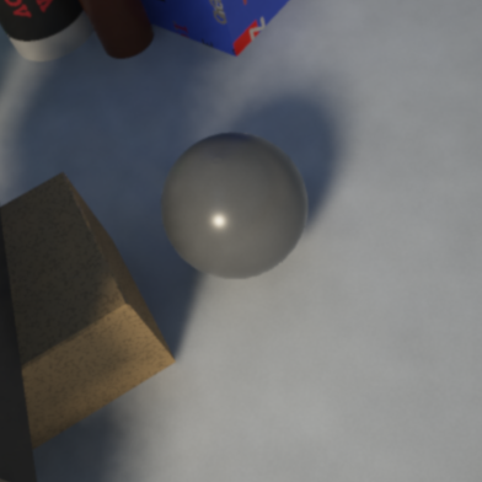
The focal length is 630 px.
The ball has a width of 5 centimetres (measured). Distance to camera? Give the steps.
Physical span ≈ 5.0 cm, as given
Endpoints: (181, 258), (286, 153)
Span in pixels = √((286 − 181)² + (258 − 153)²) = 148 px
Distance from the camera = focal length × physical span / span in pixels = 630 × 5.0 / 148 = 21.3 cm
